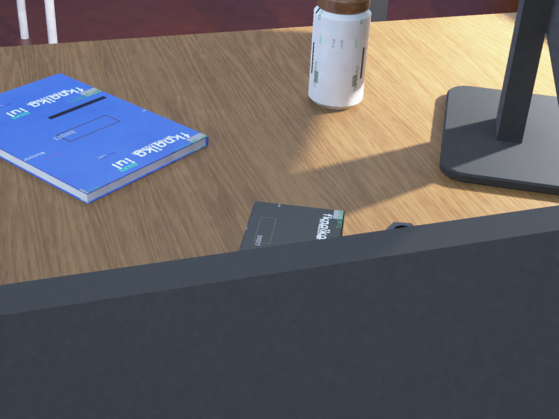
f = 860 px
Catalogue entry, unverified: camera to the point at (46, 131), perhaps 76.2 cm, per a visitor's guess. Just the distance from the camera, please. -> Close to 84.1 cm.
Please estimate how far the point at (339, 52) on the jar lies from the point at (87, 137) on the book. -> I'd say 27.6 cm.
